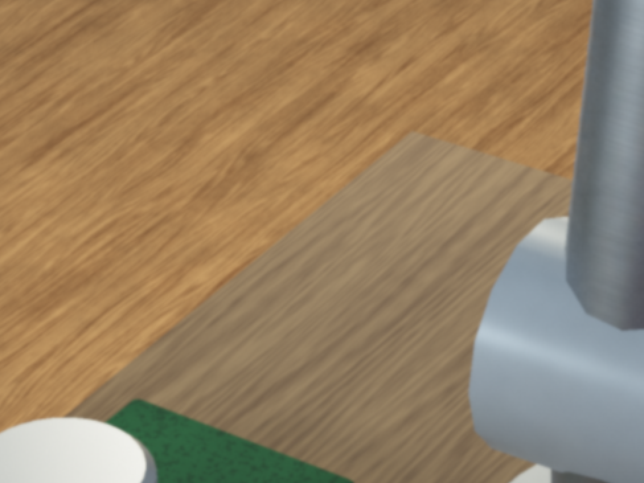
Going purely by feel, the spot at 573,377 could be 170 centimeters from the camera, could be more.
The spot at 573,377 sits 125 centimeters from the camera.
